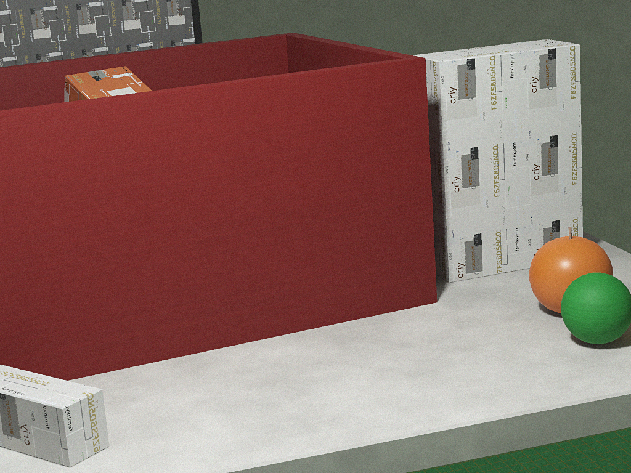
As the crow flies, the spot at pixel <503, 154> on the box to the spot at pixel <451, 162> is 0.053 m.
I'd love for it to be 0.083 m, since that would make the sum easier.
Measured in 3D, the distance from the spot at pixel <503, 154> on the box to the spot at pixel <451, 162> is 0.053 m.
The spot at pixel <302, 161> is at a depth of 1.041 m.
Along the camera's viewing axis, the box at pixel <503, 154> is 1.162 m out.
